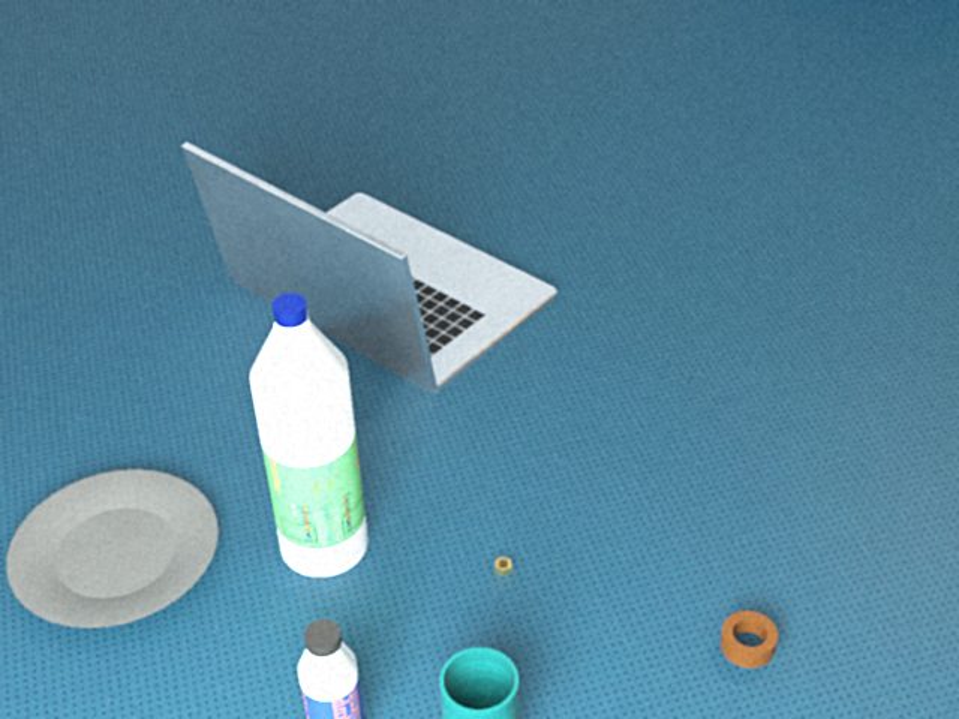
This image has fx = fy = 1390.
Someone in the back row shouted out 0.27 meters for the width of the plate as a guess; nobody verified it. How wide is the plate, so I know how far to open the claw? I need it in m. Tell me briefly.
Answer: It measures about 0.21 meters.
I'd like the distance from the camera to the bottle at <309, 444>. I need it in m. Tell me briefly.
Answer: Roughly 1.26 meters from the viewpoint.
